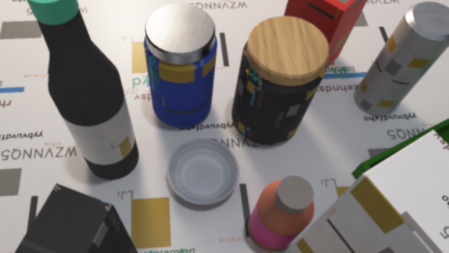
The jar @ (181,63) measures 2.7in across.
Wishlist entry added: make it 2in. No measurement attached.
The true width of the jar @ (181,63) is 2.7in.
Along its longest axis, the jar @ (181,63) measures 5.4in.
